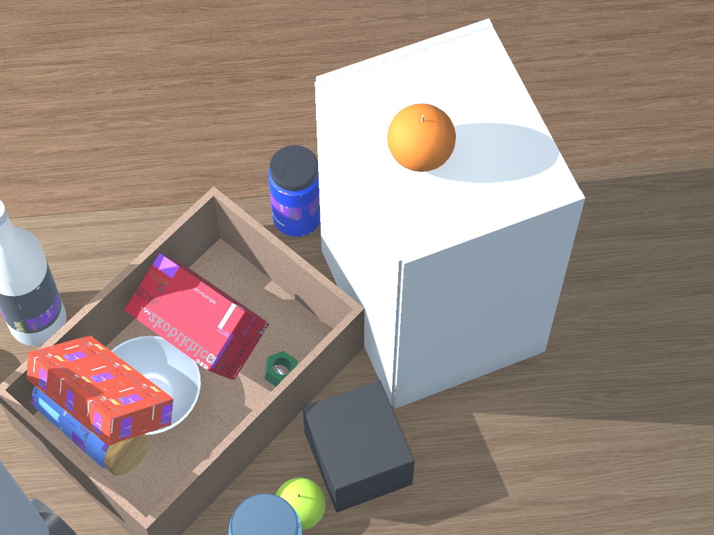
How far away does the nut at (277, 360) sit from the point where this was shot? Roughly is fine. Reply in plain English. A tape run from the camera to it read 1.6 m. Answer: Based on your figure, 1.6 m.
